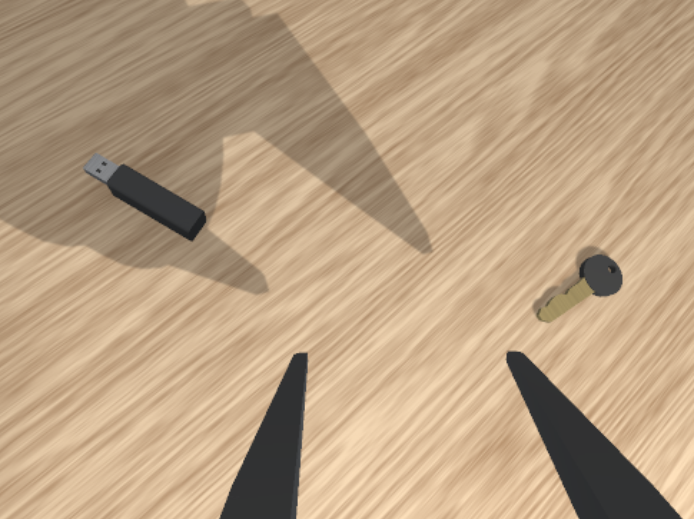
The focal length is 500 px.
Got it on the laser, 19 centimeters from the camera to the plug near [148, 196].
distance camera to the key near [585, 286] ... 22.7 centimeters
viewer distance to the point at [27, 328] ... 18.2 centimeters
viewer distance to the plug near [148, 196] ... 19 centimeters
